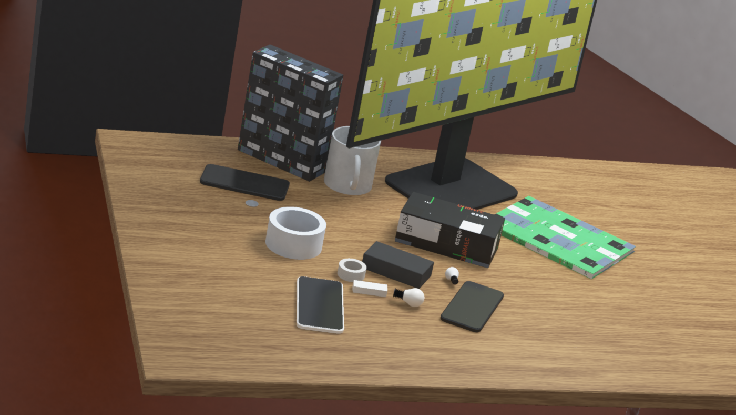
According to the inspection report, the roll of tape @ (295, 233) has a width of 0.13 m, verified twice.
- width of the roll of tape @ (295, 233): 0.13 m
